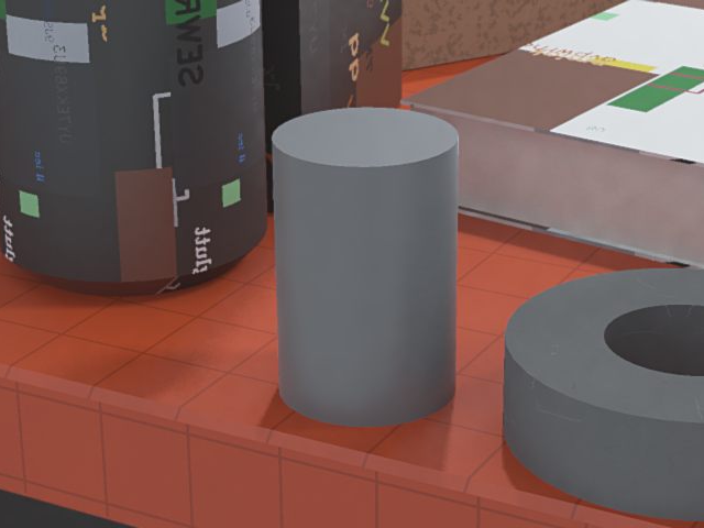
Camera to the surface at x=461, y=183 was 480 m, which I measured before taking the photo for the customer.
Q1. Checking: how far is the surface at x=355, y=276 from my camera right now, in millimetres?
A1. That's 361 millimeters.

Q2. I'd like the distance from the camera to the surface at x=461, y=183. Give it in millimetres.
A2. Roughly 477 millimeters. The 480 m figure must have the wrong number or unit.

